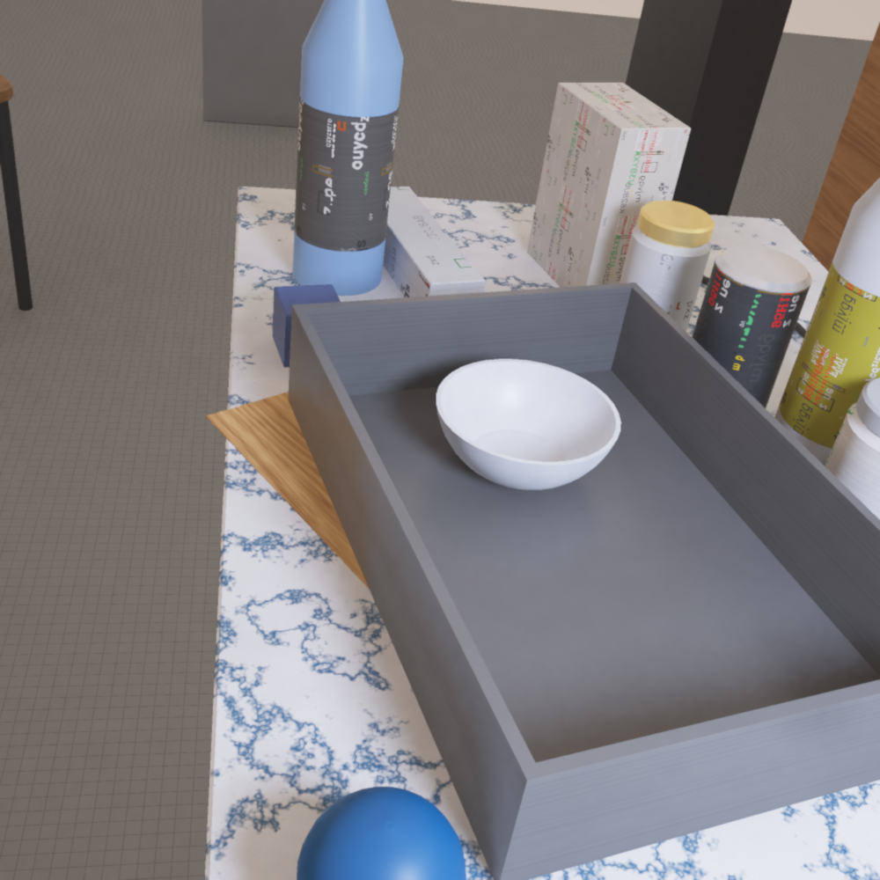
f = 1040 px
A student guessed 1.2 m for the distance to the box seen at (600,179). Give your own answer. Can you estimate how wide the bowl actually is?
0.118 m.
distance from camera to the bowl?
0.72 m.
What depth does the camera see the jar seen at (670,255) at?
0.778 m.
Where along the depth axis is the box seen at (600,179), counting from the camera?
0.838 m.
